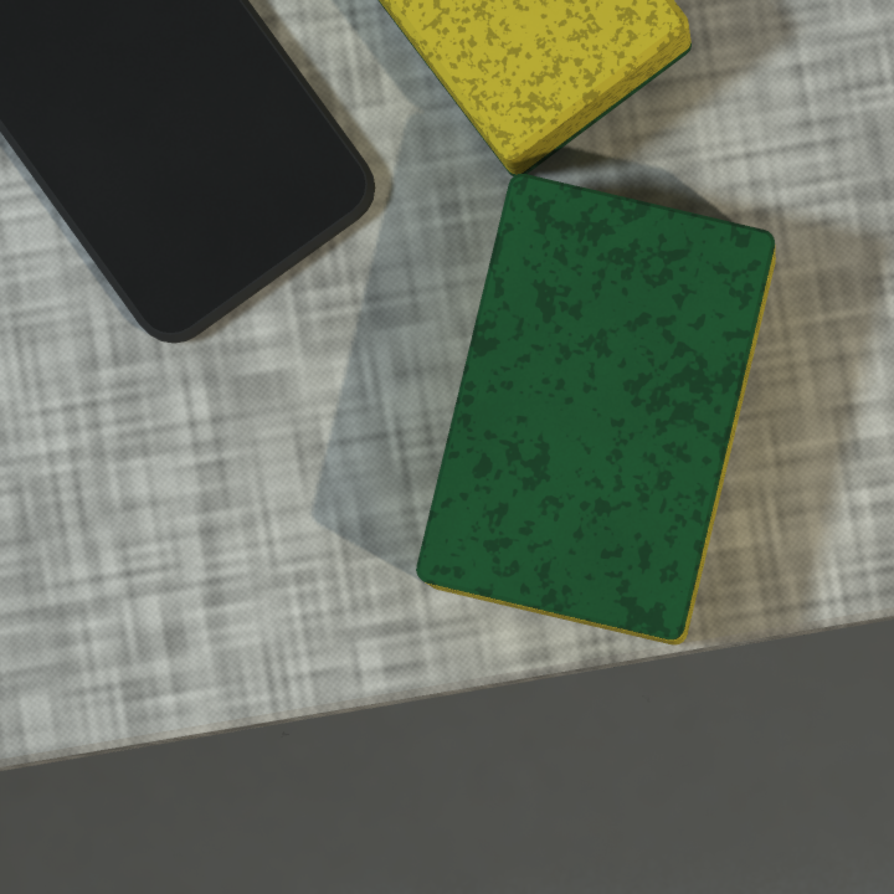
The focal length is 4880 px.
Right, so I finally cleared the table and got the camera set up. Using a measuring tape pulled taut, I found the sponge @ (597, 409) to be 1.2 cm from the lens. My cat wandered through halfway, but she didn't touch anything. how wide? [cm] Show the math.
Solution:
1.2 cm can't be right, so I'll go by the picture.
Depth ≈ 122.5 cm
Opposite edges: (462, 377), (733, 441)
Apparent span = √((733 - 462)² + (441 - 377)²) = 278 px
True span = depth × apparent span / focal length = 122.5 × 278 / 4880 = 7.0 cm
